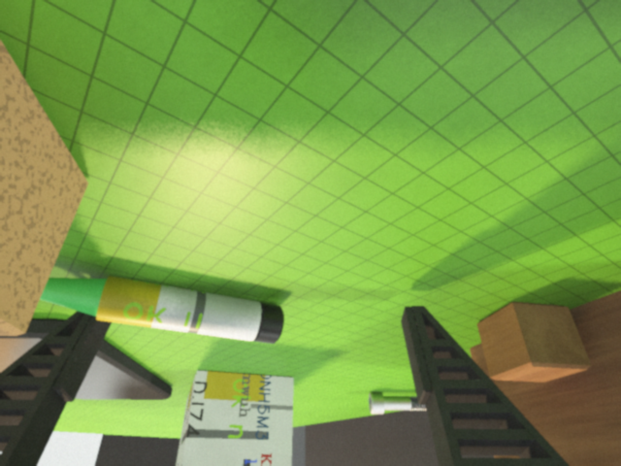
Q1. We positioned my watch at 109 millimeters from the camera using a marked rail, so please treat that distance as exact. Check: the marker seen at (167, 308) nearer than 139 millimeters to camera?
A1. yes

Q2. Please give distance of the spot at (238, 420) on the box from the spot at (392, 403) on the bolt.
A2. 121 millimeters

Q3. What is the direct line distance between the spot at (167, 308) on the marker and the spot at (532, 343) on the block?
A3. 123 millimeters

